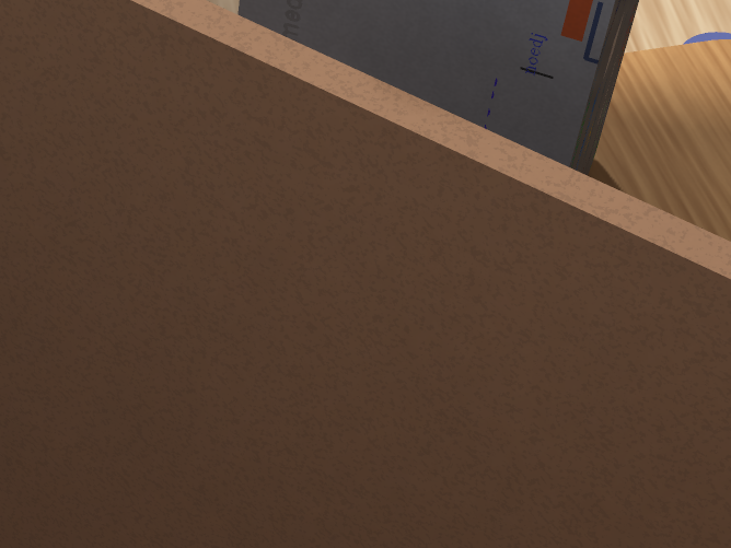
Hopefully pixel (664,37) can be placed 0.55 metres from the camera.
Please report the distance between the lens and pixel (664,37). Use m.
0.683 metres
